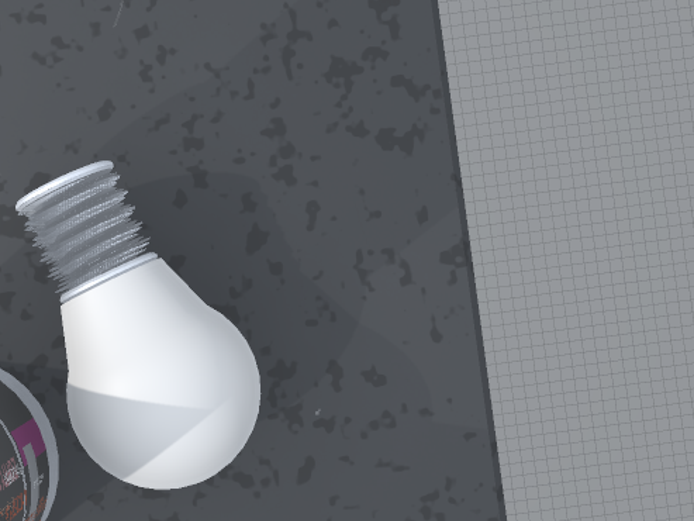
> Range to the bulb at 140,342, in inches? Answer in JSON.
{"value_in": 12.1}
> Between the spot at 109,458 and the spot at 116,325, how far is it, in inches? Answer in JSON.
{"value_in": 1.2}
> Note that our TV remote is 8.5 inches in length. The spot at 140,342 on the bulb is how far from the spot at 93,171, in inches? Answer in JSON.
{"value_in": 1.6}
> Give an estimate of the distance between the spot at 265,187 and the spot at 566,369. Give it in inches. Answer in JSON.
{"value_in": 32.4}
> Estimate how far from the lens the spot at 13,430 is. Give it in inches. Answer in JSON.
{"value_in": 12.1}
